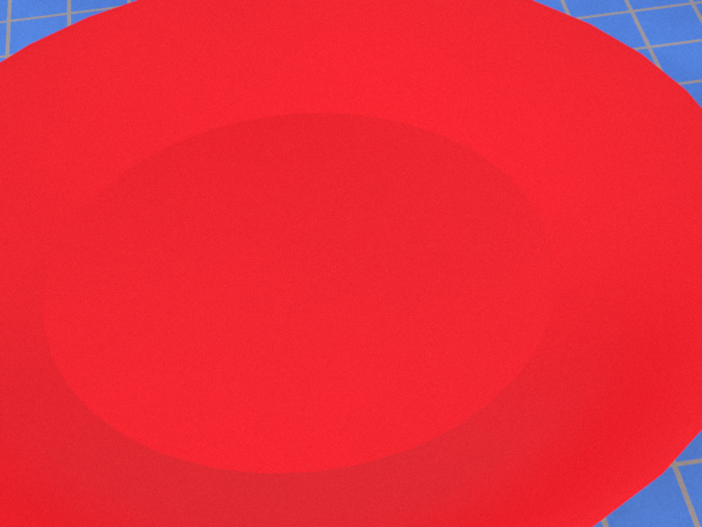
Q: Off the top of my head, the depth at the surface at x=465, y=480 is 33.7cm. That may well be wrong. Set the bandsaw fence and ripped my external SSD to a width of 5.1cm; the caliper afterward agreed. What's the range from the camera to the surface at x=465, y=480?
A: around 32.3cm
